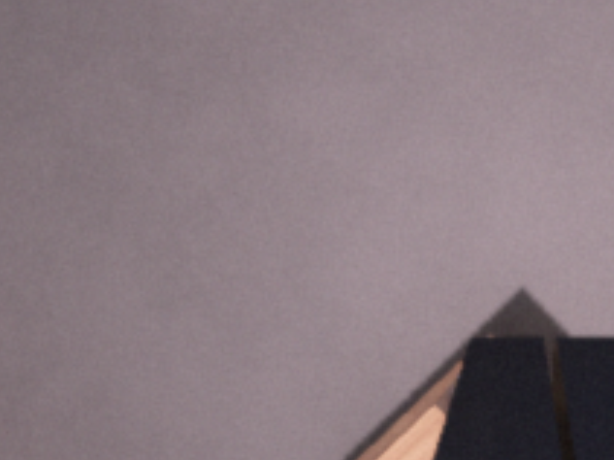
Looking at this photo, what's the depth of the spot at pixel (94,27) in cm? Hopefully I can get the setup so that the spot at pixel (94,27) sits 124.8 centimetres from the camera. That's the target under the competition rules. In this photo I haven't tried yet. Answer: 27.8
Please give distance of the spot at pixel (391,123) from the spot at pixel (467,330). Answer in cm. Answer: 4.4
